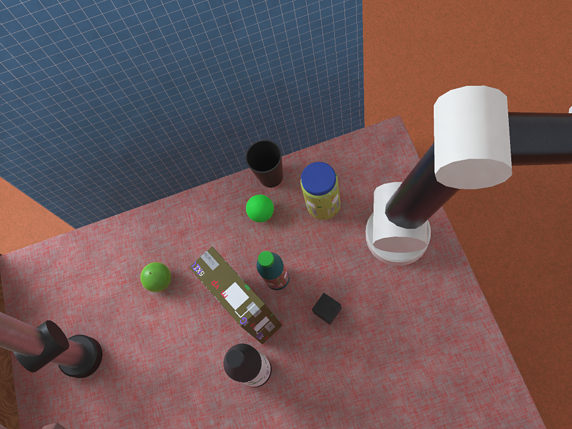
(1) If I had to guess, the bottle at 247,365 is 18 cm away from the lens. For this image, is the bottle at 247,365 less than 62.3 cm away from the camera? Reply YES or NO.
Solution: NO
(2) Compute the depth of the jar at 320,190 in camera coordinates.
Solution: 114.7 cm
